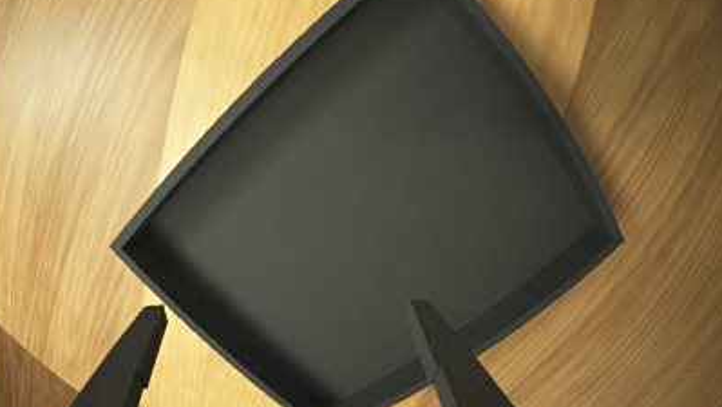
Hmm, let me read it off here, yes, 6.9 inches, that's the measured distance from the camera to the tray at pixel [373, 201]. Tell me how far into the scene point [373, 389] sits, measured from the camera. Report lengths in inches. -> Depth: 8 inches.
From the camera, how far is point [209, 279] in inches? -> The camera is 7.4 inches from point [209, 279].
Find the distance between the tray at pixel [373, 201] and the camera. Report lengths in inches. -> That's given as 6.9 inches.
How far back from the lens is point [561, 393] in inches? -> 8.6 inches.
